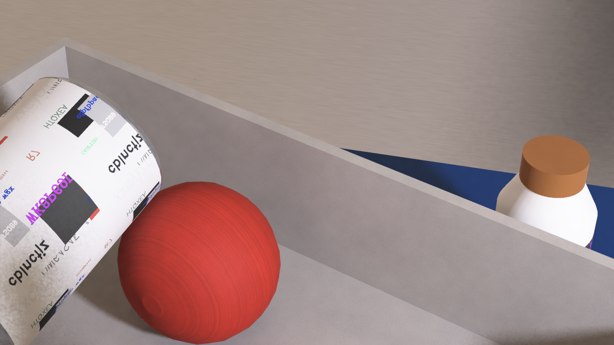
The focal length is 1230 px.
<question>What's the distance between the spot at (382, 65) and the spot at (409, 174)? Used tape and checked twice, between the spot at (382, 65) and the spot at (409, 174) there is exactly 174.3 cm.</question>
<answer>174.3 cm</answer>
